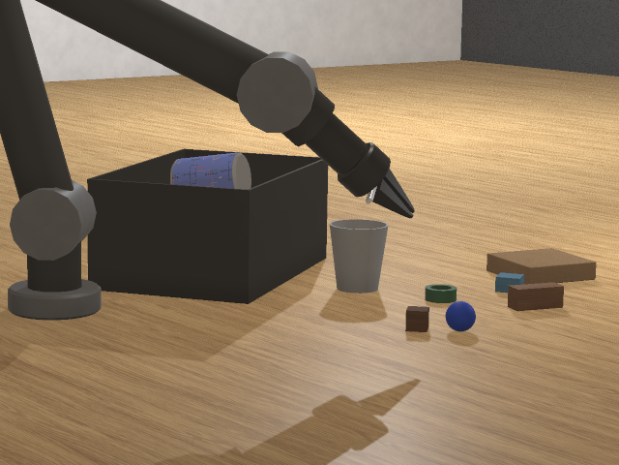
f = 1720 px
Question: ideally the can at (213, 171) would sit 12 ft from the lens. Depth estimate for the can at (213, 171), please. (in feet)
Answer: 8.7 ft.

